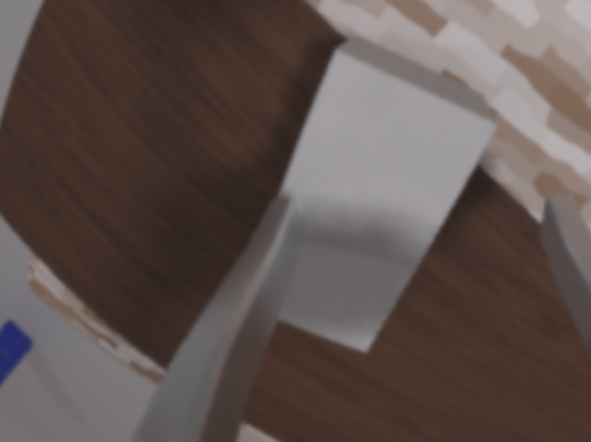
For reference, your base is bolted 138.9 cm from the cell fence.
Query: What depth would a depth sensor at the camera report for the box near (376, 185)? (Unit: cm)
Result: 16.2 cm, roughly.
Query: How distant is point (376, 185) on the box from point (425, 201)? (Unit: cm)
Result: The distance is about 2 cm.
